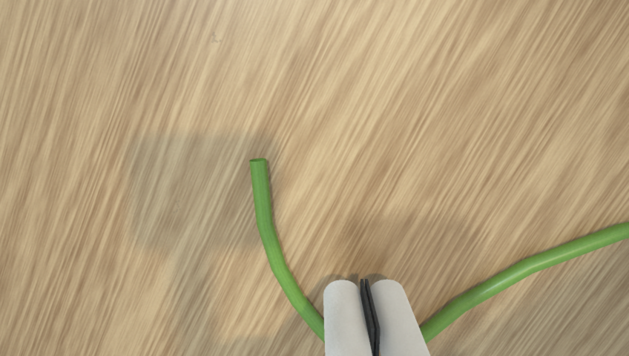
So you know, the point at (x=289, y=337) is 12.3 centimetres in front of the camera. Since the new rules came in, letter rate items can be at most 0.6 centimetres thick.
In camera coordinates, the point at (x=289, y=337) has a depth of 12.3 centimetres.
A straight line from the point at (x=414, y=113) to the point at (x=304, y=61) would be 3.5 centimetres long.
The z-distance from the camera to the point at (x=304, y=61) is 10.1 centimetres.
